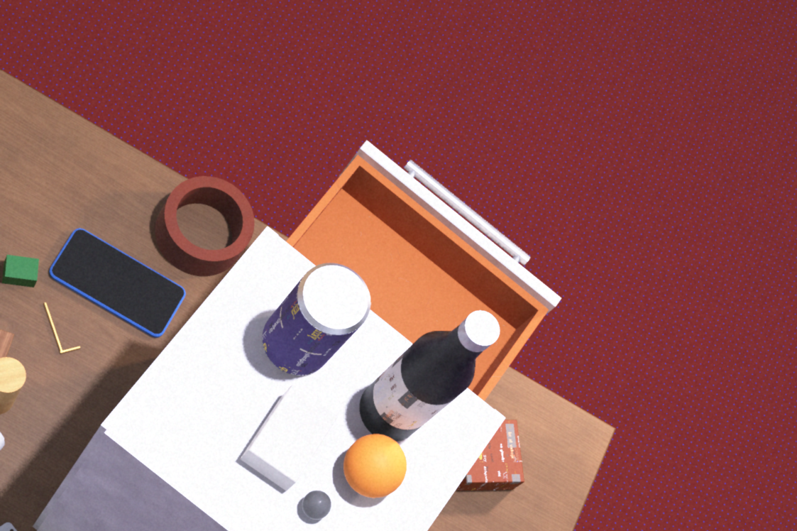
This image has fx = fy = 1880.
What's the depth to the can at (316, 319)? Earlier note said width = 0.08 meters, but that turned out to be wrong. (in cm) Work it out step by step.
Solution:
Real size ≈ 6.4 cm
Edge pixels: (288, 293), (342, 344)
Size in pixels = √((342 - 288)² + (344 - 293)²) = 74 px
Distance = focal length × real size / size in pixels = 1880 × 6.4 / 74 = 162.6 cm
